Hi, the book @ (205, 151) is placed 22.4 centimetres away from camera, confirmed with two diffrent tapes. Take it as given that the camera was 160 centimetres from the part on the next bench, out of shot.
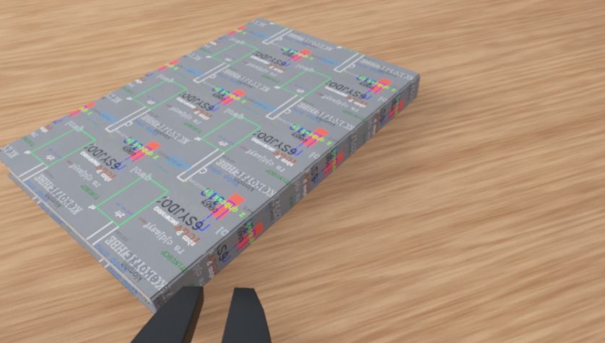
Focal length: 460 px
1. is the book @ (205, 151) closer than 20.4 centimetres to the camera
no
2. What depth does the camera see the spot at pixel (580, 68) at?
Depth: 30 centimetres.
